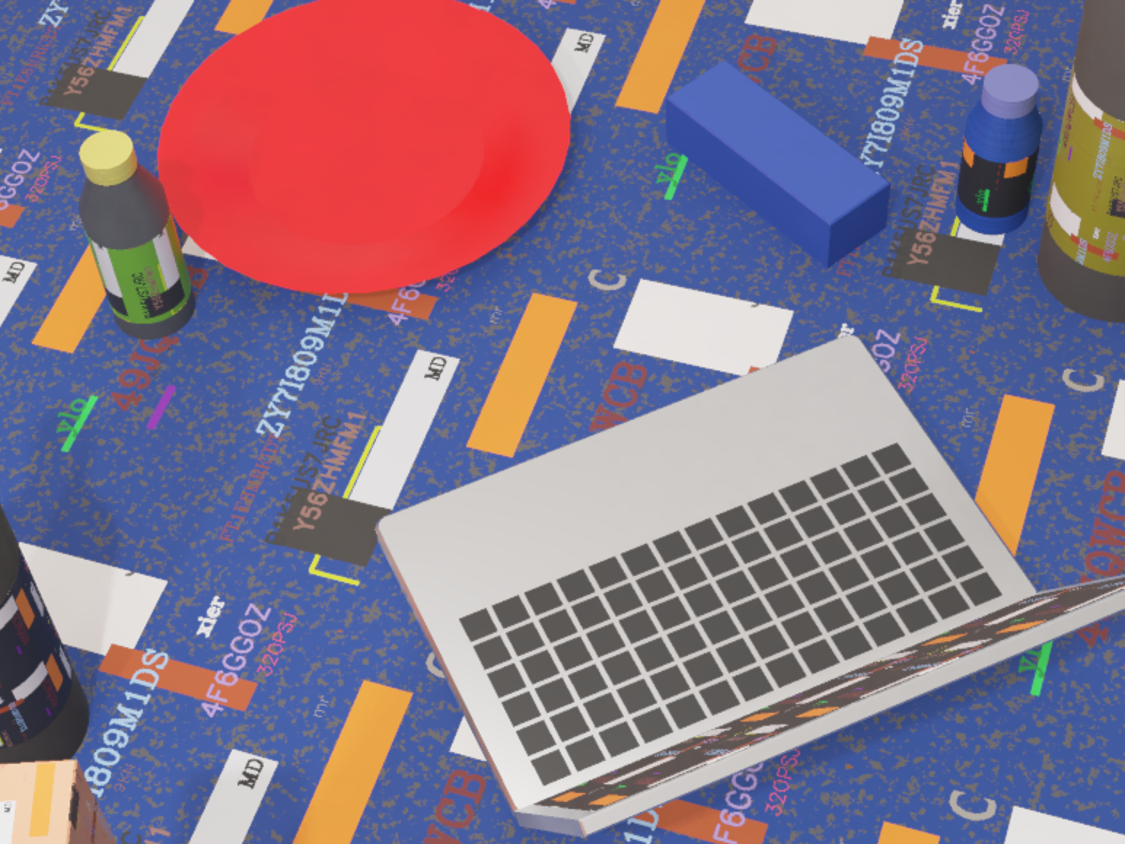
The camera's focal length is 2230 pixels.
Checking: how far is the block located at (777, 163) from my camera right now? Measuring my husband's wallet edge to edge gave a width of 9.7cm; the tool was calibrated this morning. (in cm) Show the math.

Real span ≈ 5.9 cm
Endpoints: (744, 202), (807, 122)
Span in pixels = √((807 − 744)² + (202 − 122)²) = 102 px
Depth = focal length × real span ÷ span in pixels = 2230 × 5.9 ÷ 102 = 129.0 cm
